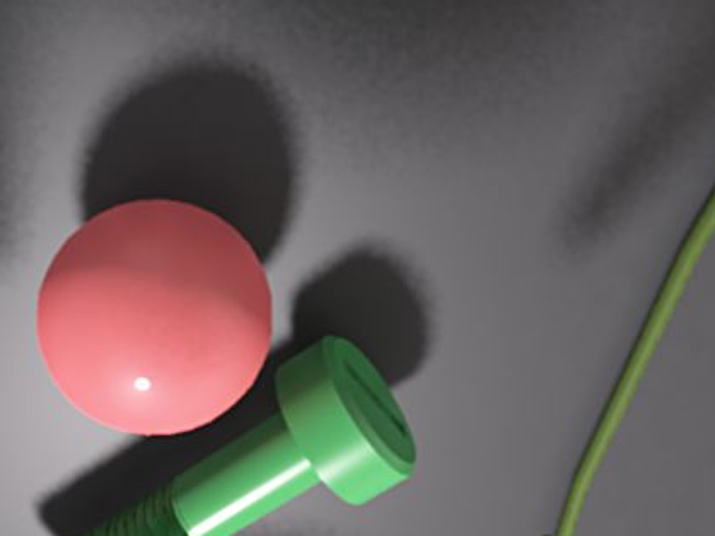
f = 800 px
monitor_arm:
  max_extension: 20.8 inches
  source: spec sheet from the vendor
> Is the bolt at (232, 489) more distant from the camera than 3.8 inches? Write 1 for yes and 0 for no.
1
